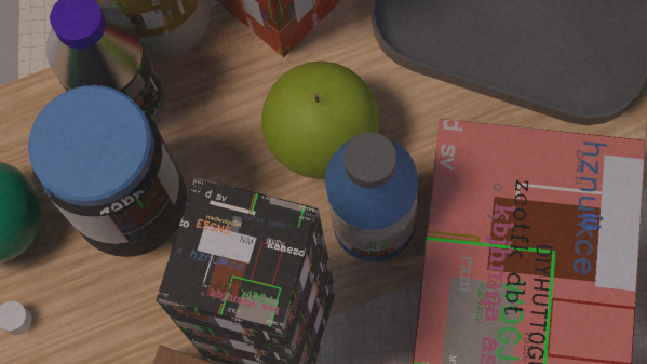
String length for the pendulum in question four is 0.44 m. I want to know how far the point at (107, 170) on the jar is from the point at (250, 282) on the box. It comes to 0.144 m.
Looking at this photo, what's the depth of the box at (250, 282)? Approximately 0.666 m.
